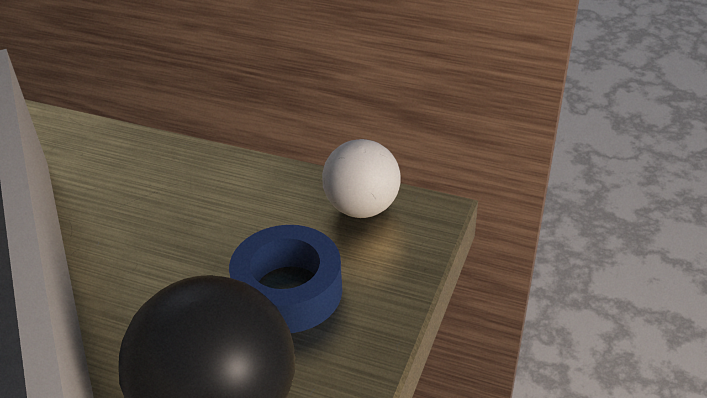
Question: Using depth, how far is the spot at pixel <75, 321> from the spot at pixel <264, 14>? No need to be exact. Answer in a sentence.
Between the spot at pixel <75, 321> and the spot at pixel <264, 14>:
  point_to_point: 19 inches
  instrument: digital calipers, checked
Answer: The segment joining the spot at pixel <75, 321> and the spot at pixel <264, 14> has a length of 19 inches.

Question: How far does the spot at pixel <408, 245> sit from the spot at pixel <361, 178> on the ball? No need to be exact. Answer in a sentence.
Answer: From the spot at pixel <361, 178> on the ball to the spot at pixel <408, 245> it is 2 inches.

